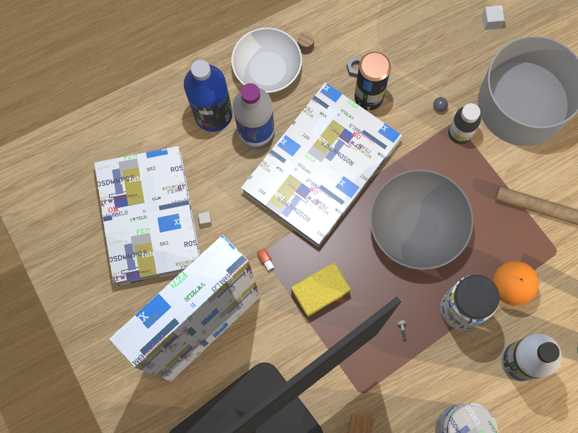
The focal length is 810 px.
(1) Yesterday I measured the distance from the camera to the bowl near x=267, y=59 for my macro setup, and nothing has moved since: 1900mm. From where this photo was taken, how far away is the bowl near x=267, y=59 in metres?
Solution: 1.9m
